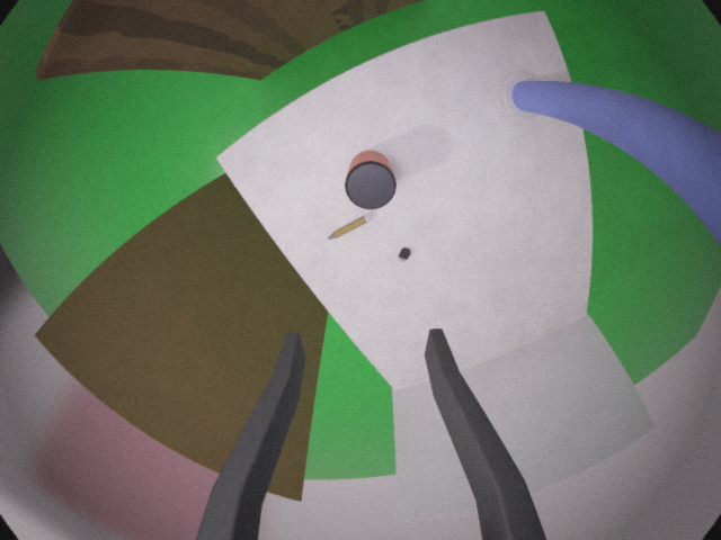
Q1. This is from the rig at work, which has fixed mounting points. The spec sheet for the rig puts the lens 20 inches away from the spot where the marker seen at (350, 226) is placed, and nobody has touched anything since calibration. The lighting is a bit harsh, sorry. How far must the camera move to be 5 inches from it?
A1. It works out to 15 inches.

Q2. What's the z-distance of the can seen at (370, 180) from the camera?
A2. That's 14.3 inches.

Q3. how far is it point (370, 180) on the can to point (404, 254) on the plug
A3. It comes to 8.6 inches.

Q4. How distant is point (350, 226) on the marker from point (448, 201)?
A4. It comes to 7.6 inches.

